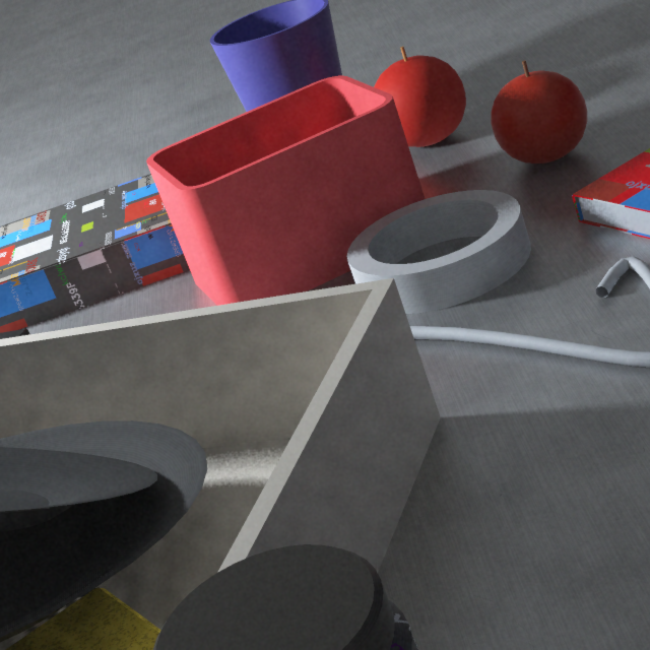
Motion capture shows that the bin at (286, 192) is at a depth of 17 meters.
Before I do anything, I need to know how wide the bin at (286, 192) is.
Around 0.15 meters
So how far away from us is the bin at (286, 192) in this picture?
That 17 meters doesn't fit this picture. I'd estimate 0.817 meters.
